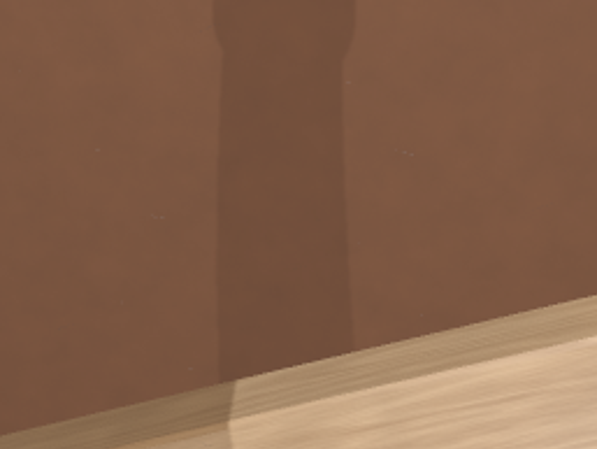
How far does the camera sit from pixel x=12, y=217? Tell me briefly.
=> Roughly 1.33 m from the viewpoint.
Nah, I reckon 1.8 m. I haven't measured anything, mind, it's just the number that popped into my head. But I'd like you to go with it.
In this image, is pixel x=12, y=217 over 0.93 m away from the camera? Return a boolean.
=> true
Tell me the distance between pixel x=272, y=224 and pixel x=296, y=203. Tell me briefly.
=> 0.04 m or so.
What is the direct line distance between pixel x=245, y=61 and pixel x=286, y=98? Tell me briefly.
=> Just about 0.07 m.
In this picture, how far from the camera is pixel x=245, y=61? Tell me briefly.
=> Close to 1.21 m.
